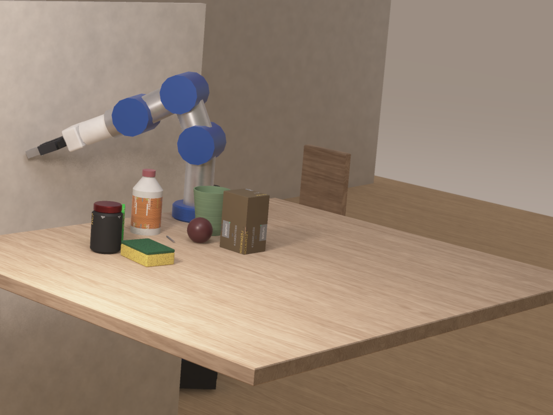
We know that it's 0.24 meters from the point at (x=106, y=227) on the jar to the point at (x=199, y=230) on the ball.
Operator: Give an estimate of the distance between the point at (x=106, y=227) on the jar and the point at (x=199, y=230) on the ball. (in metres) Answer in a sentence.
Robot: A straight line from the point at (x=106, y=227) on the jar to the point at (x=199, y=230) on the ball would be 0.24 meters long.
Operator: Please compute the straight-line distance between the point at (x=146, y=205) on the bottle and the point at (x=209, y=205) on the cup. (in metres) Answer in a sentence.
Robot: Measured in 3D, the distance from the point at (x=146, y=205) on the bottle to the point at (x=209, y=205) on the cup is 0.14 meters.
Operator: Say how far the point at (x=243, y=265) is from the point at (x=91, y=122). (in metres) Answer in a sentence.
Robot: The segment joining the point at (x=243, y=265) and the point at (x=91, y=122) has a length of 0.63 meters.
